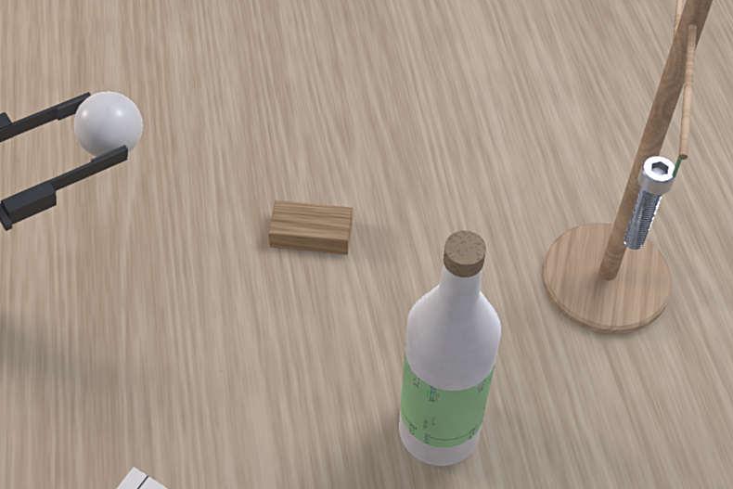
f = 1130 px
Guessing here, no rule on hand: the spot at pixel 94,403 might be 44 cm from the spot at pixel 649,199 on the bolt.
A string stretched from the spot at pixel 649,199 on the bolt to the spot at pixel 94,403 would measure 55.9 cm.
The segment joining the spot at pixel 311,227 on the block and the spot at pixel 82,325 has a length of 25.1 cm.
